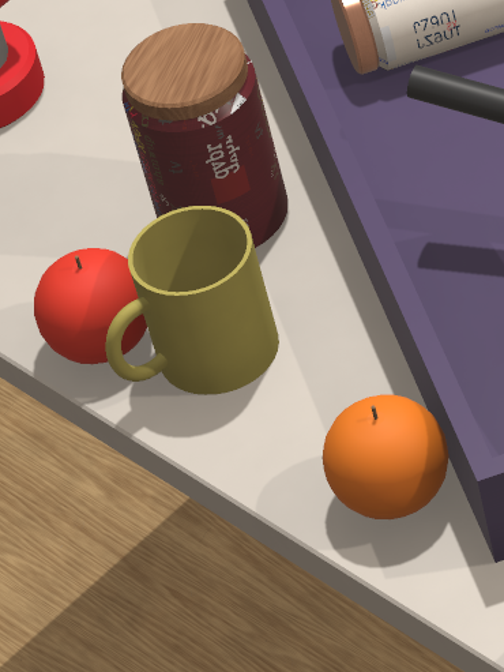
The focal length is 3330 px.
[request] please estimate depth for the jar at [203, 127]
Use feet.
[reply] 7.1ft from the camera.
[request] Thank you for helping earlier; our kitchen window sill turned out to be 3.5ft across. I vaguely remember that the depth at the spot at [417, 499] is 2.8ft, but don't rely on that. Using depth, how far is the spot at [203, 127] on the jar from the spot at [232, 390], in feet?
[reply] ~0.6ft
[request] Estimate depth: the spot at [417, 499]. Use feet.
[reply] Its depth is about 6.6ft.
